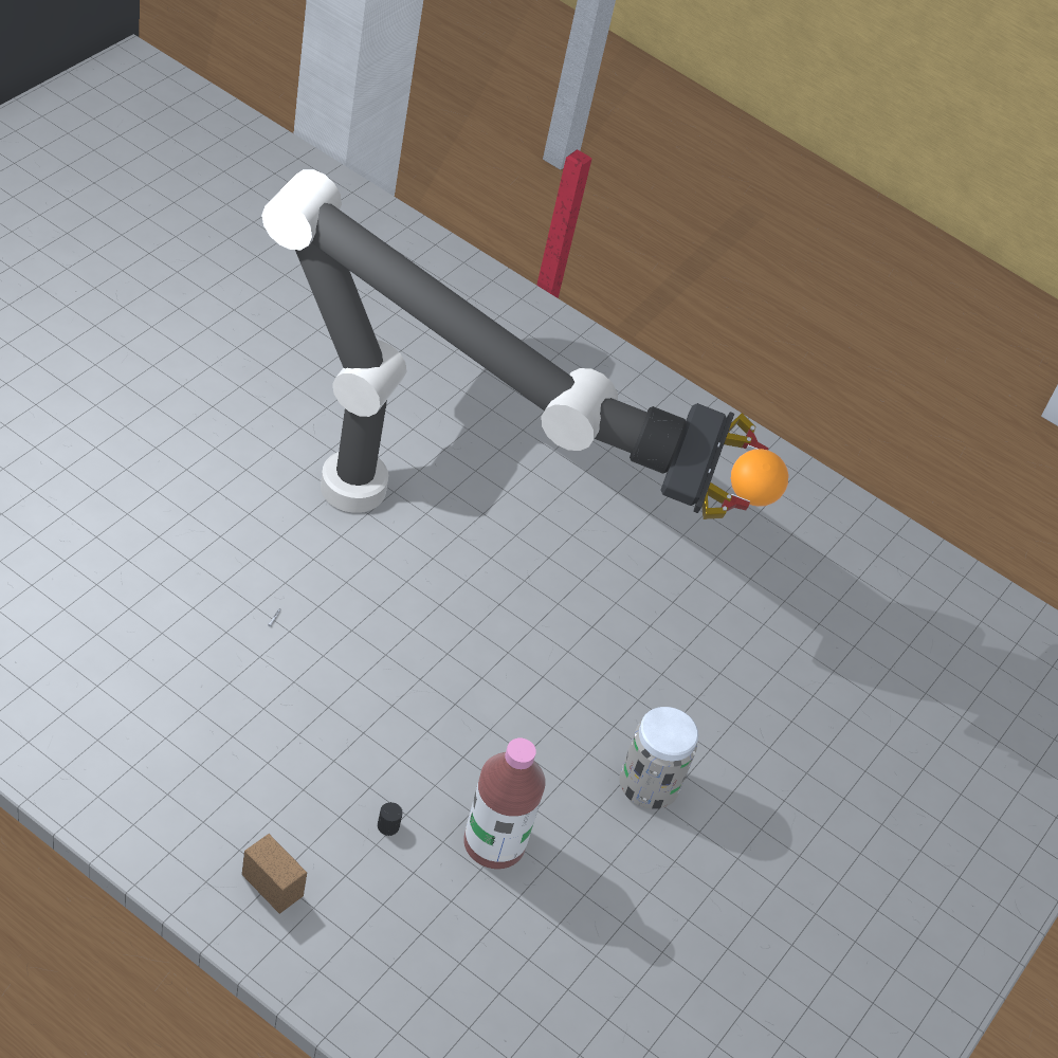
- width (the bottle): 0.07 meters.
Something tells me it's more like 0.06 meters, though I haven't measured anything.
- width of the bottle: 0.07 meters.
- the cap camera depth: 2.05 meters.
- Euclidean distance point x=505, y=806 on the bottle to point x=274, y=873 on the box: 0.25 meters.
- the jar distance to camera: 2.07 meters.
